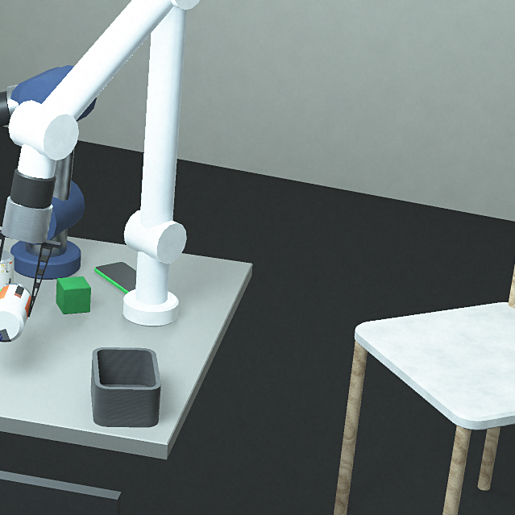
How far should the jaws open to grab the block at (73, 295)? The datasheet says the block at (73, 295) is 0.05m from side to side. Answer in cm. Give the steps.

Actual span ≈ 5.0 cm (your figure)
No estimate is needed, so the answer is 5.0 cm.
